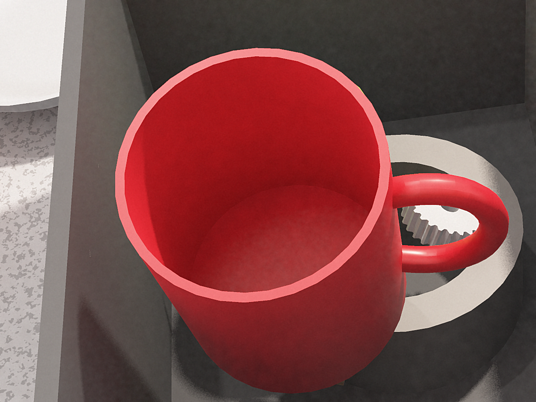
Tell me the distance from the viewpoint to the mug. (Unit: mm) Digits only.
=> 496
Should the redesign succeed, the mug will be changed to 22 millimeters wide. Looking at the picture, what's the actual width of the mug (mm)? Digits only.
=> 91
